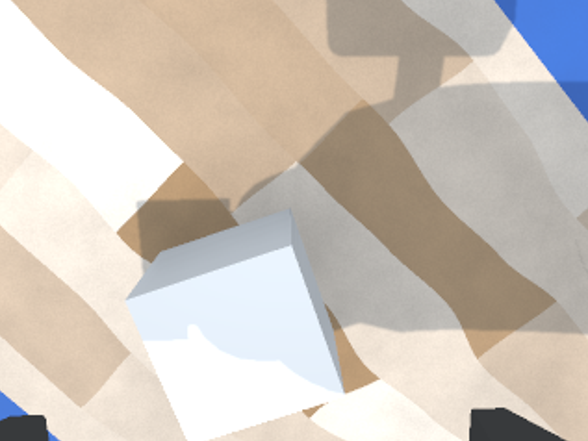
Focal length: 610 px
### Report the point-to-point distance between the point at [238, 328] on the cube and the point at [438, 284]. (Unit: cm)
9

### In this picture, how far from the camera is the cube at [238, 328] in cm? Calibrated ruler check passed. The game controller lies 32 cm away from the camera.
18

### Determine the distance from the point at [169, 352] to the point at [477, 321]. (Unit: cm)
12

